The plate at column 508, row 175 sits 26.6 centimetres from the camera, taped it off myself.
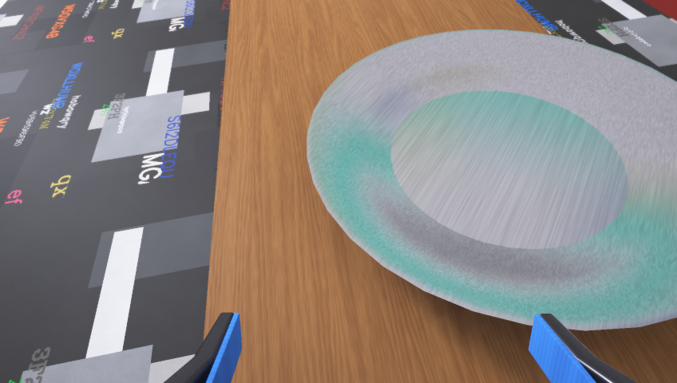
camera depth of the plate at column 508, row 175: 26.6 centimetres.
